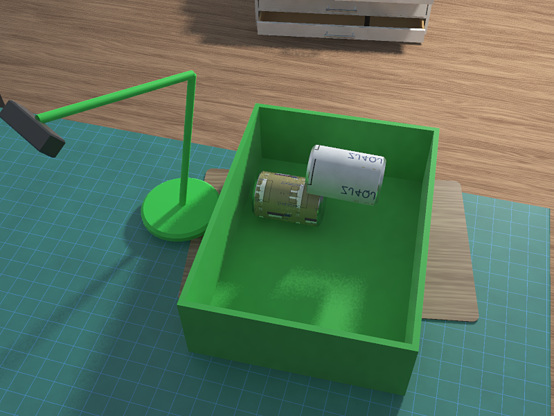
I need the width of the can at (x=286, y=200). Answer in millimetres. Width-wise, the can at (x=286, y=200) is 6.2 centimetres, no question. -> 62 mm
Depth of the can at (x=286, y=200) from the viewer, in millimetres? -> roughly 848 mm
